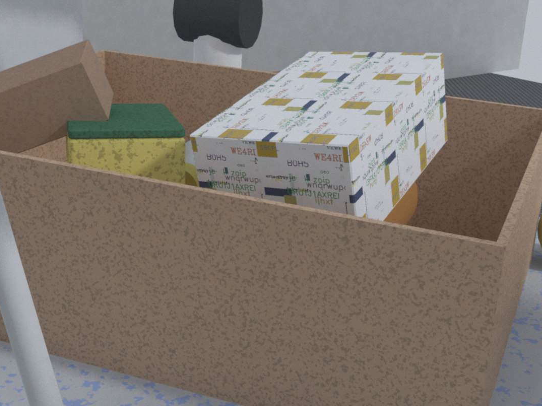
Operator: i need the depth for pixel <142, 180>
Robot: Approximately 45.3cm.
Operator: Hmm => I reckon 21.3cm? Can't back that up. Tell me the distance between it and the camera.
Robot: I'd estimate 45.3cm.
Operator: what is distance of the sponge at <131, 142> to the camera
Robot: Roughly 54.6cm from the viewpoint.
